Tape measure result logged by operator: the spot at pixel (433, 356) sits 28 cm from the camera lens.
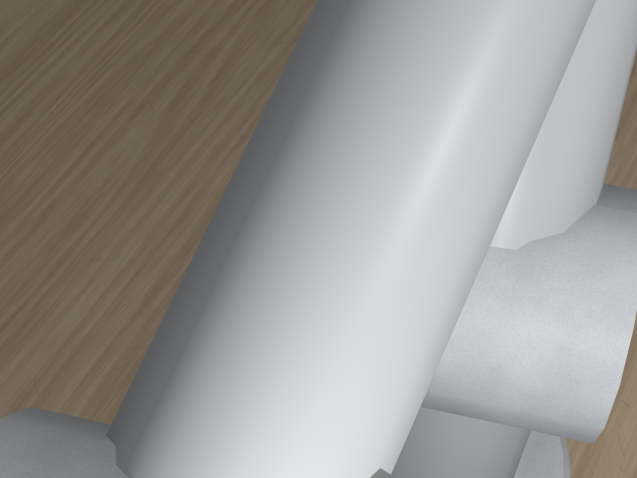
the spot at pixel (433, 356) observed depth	28 cm.
